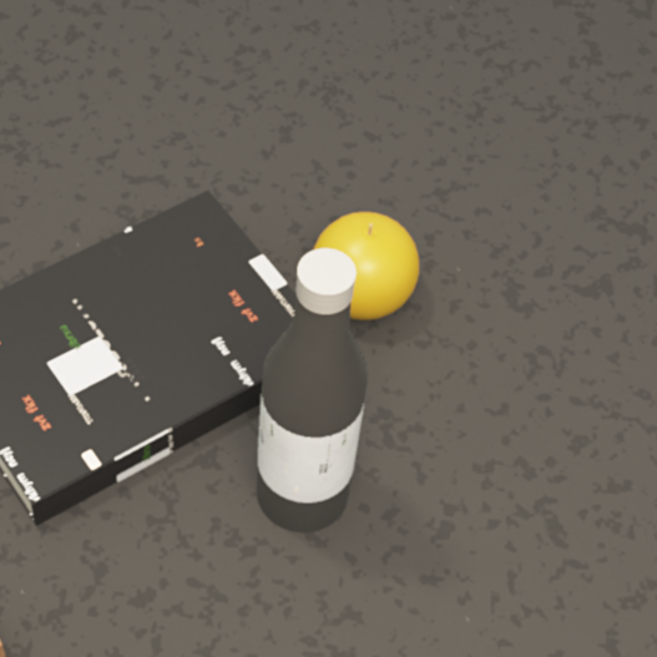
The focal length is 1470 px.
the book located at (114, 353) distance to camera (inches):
38
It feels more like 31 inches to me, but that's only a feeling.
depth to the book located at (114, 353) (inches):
38
